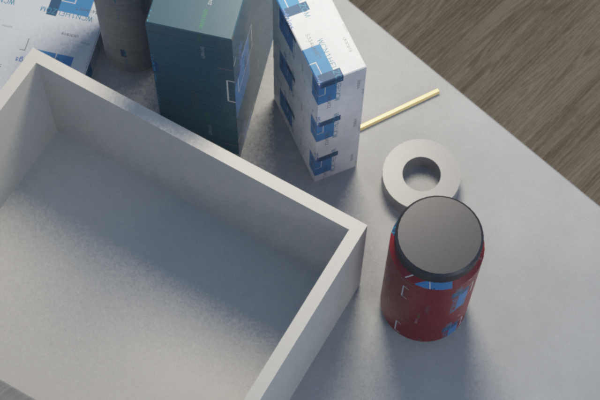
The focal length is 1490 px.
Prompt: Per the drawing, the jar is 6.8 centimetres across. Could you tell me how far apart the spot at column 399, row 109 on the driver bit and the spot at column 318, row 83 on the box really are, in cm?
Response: 19.2

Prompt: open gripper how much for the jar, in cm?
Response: 6.8

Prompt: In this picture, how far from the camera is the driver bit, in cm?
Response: 127.9

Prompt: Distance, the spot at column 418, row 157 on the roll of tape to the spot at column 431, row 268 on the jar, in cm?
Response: 19.4

